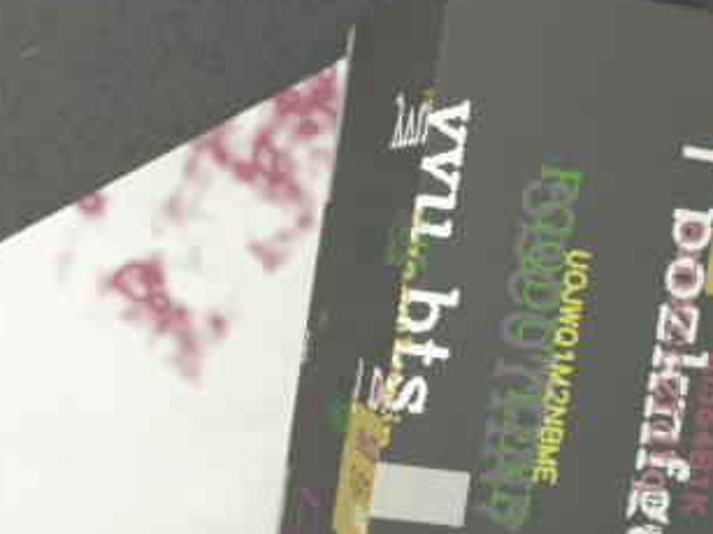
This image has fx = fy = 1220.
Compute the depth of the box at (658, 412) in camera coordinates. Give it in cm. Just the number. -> 26
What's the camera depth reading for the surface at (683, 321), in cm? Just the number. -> 26
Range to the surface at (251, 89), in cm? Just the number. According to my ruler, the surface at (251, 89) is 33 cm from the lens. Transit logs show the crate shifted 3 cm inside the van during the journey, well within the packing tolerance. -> 33
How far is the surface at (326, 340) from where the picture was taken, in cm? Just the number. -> 31
